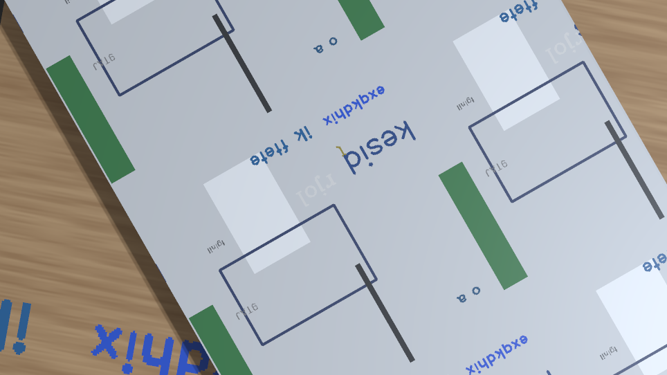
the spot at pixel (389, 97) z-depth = 30 centimeters
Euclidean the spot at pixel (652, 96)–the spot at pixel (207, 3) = 15 centimeters
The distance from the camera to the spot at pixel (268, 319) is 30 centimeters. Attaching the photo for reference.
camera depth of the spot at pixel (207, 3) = 30 centimeters
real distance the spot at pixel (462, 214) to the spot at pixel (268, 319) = 7 centimeters
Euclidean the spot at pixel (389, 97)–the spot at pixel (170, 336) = 11 centimeters
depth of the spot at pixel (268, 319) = 30 centimeters
